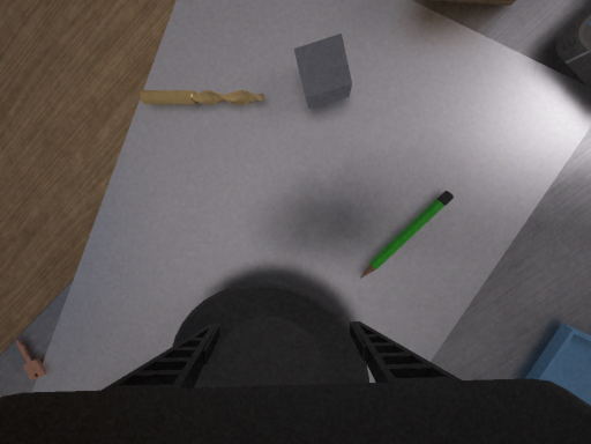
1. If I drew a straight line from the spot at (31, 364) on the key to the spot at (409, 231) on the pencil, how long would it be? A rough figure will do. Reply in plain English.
39 cm
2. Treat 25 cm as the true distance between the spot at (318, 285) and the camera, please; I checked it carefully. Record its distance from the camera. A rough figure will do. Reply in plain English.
That's 25 cm.
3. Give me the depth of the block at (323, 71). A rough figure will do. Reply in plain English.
19 cm.
